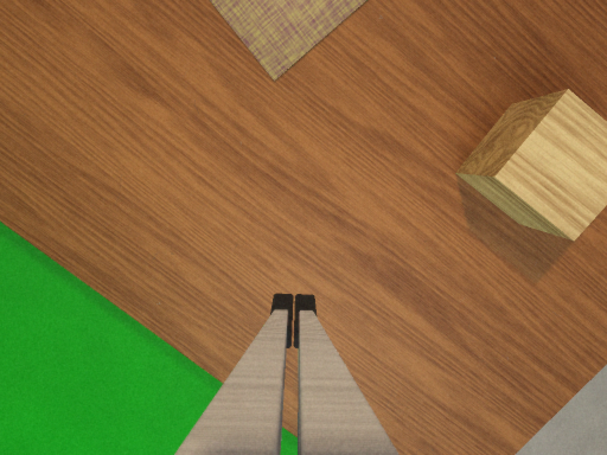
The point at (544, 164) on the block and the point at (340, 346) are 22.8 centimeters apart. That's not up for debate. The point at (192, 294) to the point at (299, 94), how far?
It comes to 20.4 centimeters.
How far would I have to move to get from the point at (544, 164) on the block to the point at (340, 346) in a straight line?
Based on your figure, 22.8 centimeters.
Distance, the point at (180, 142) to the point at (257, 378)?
Straight line: 27.8 centimeters.
